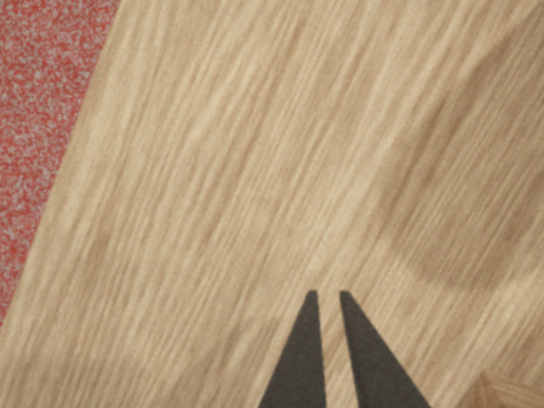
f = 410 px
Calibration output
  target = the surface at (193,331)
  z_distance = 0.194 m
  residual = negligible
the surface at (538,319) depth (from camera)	0.175 m.
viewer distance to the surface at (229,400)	0.202 m.
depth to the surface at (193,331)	0.194 m.
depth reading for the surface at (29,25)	1.09 m.
